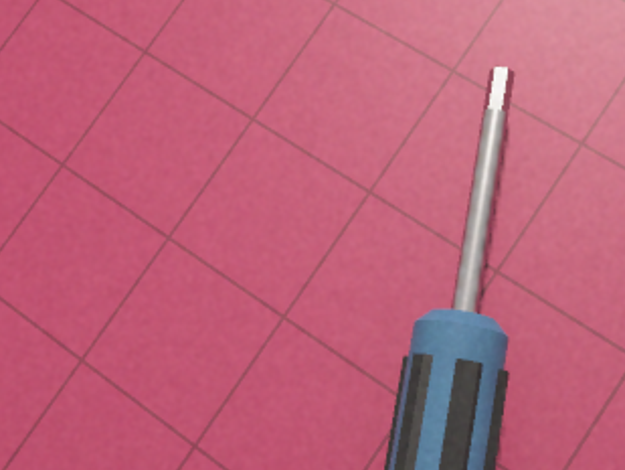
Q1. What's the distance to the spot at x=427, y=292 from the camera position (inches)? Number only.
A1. 8.9

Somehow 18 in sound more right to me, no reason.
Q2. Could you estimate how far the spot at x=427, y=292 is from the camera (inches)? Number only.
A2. 8.9

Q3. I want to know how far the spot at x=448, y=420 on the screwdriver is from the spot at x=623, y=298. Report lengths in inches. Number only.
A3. 1.9

